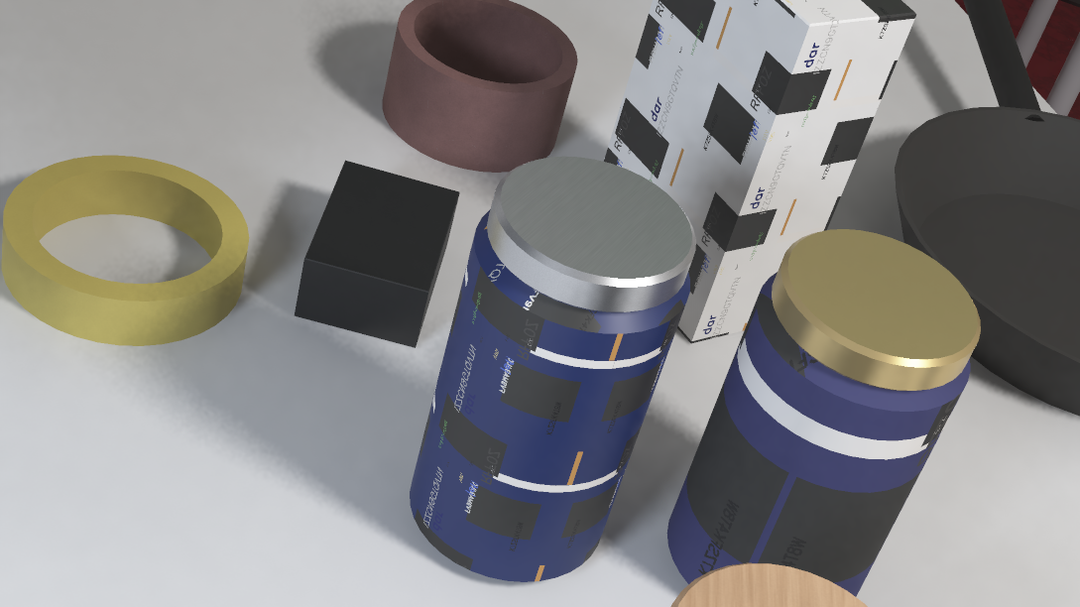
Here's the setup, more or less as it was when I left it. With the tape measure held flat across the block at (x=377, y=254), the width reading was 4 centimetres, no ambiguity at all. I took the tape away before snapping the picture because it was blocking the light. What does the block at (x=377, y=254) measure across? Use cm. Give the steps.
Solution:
Real span ≈ 4.0 cm (given)
No estimate is needed, so the answer is 4.0 cm.
